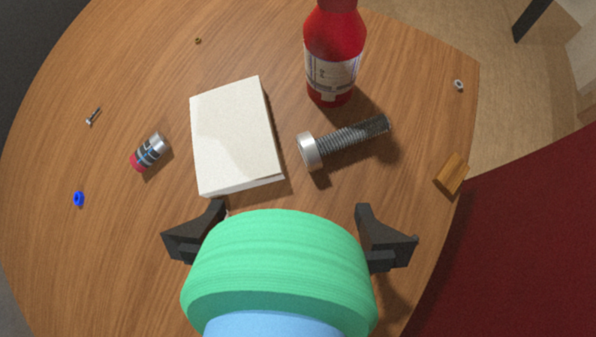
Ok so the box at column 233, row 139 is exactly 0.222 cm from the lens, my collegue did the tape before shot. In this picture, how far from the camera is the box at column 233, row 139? Roughly 0.222 metres. The 0.222 cm figure must have the wrong number or unit.
